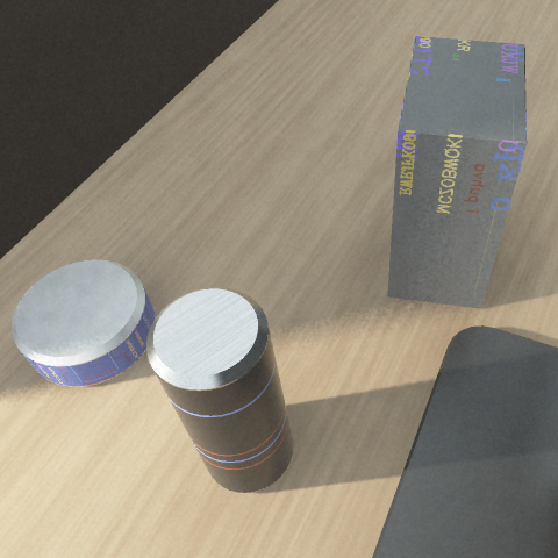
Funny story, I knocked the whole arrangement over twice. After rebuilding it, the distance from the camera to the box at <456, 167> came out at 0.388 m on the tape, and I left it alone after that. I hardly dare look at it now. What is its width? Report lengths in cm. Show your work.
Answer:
Depth ≈ 38.8 cm (given)
Edges: (396, 168), (516, 177)
Apparent size = √((516 - 396)² + (177 - 168)²) = 120 px
Focal length ≈ 600 px
Actual size = depth × apparent size / focal length = 38.8 × 120 / 600 = 7.8 cm
